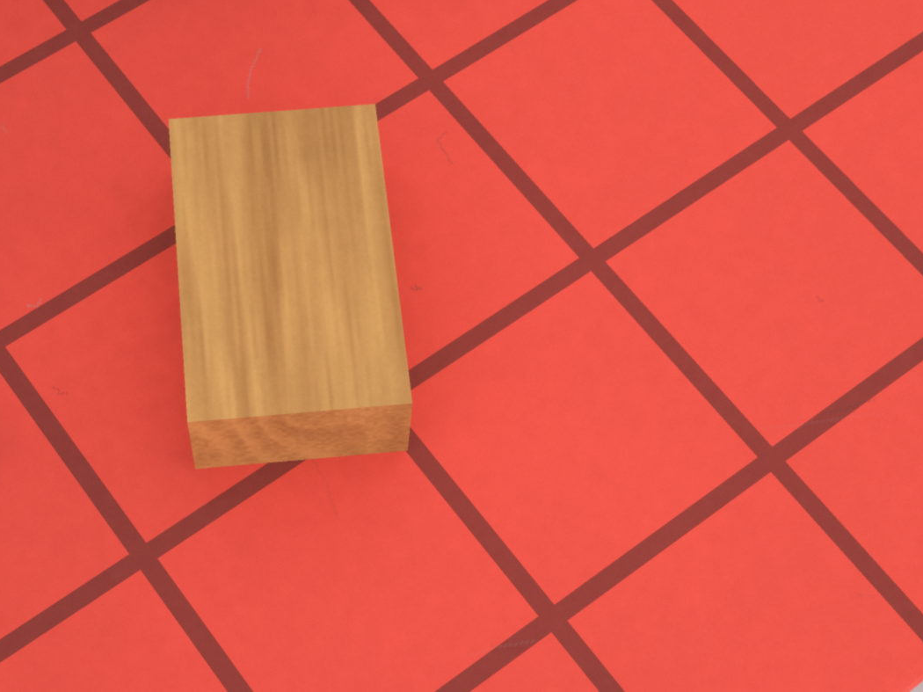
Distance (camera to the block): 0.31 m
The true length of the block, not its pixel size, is 0.064 m.
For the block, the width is 0.037 m.
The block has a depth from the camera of 0.31 m.
